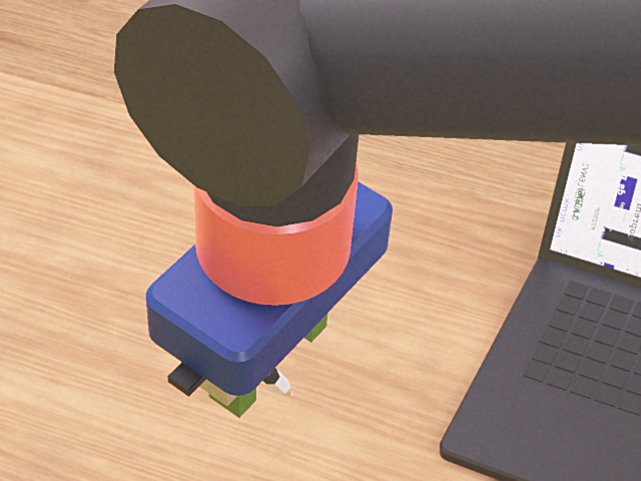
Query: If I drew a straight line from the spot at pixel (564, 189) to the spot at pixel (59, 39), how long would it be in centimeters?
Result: roughly 181.2 centimeters
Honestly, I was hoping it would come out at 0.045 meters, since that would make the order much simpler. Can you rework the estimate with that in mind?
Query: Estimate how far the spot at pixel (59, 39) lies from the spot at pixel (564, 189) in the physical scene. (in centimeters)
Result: approx 181.2 centimeters
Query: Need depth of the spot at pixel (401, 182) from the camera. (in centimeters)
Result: That's 122.7 centimeters.
